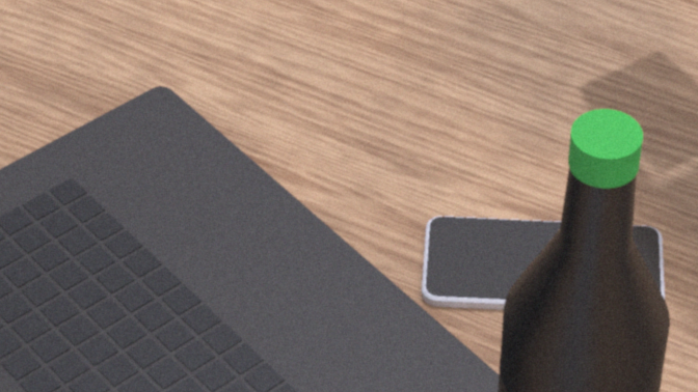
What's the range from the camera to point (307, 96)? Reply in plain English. Looks like 1.28 m.
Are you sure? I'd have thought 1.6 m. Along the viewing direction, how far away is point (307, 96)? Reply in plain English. It's 1.28 m away.
